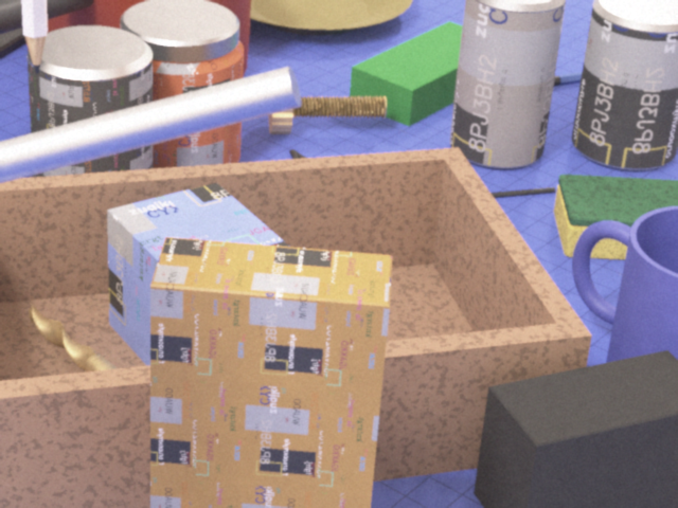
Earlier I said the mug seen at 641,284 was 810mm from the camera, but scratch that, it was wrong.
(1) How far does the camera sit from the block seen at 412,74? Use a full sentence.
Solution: The block seen at 412,74 sits 1100mm from the camera.
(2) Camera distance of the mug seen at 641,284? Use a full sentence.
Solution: Relative to the camera, the mug seen at 641,284 sits at a depth of 788mm.
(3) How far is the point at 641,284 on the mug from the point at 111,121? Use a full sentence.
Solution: The point at 641,284 on the mug and the point at 111,121 are 443mm apart.
